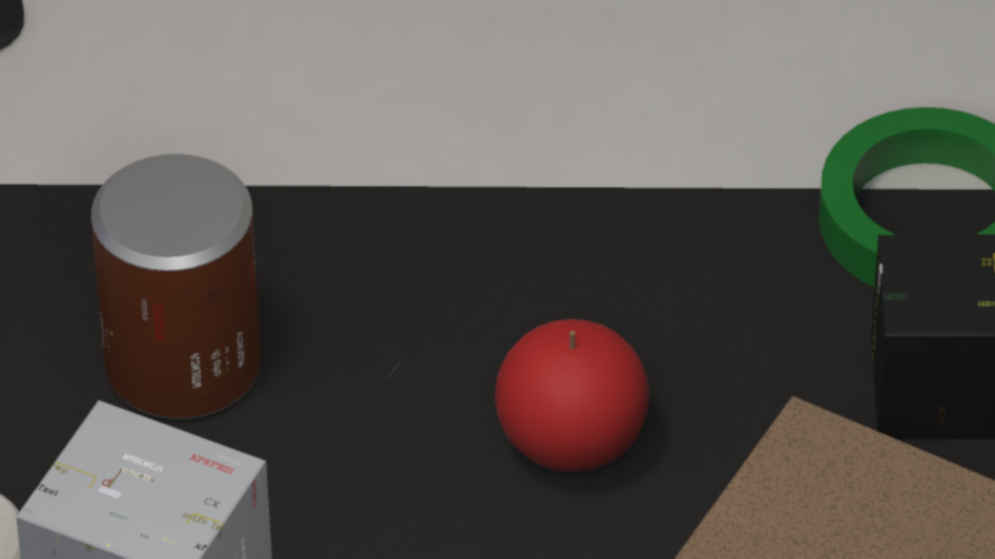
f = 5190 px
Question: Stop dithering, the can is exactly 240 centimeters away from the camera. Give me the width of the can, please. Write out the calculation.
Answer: Distance from the camera ≈ 240.0 cm, as given
Edges: (98, 292), (256, 280)
Size in pixels = √((256 − 98)² + (292 − 280)²) = 158 px
Physical size = distance from the camera × size in pixels ÷ focal length = 240.0 × 158 ÷ 5190 = 7.3 cm
